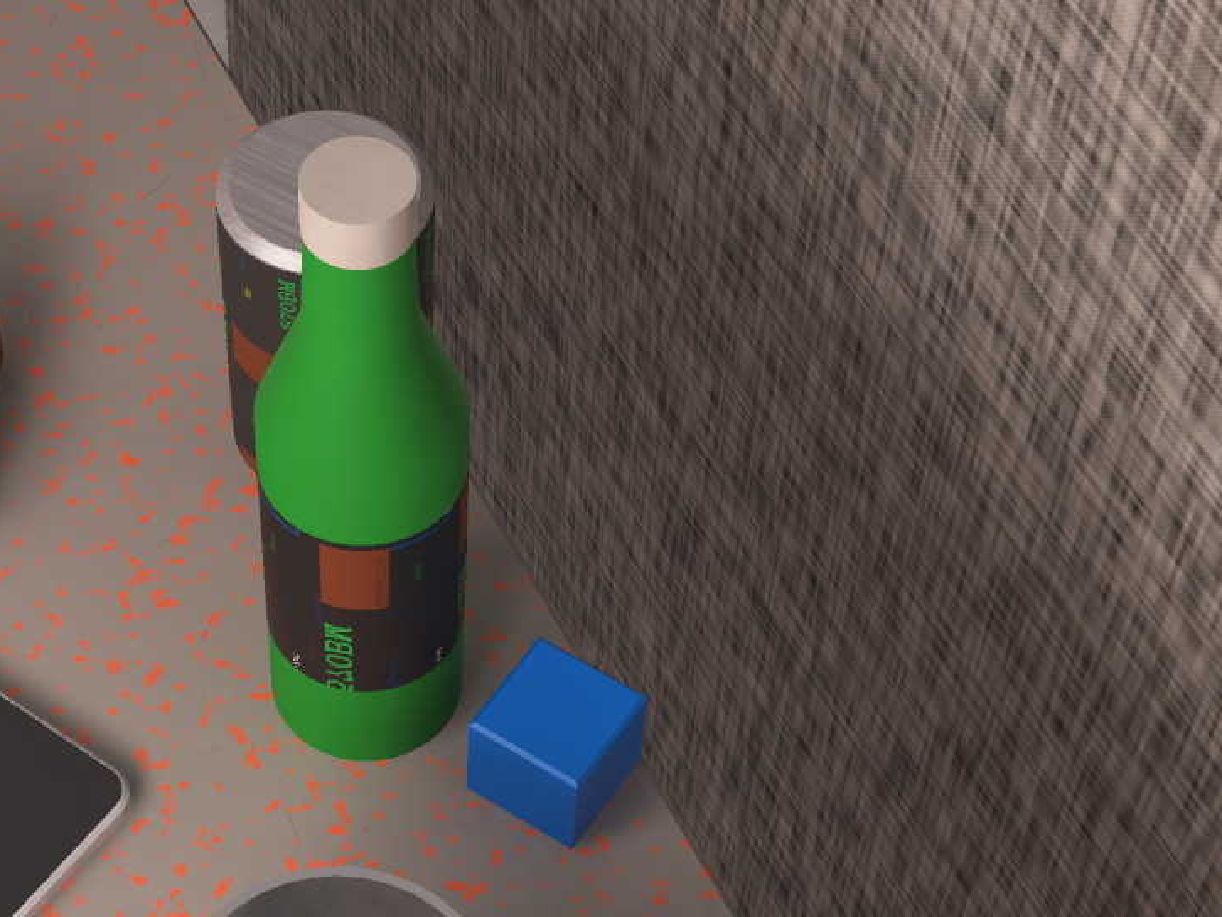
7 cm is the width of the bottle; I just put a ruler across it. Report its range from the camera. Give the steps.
Actual span = 7.0 cm (from the question)
Edge pixels: (257, 449), (467, 449)
Span in the image = 467 − 257 = 210 px
Focal length ≈ 2980 px
Distance from the camera = focal length × actual span ÷ span in the image = 2980 × 7.0 ÷ 210 = 99.3 cm
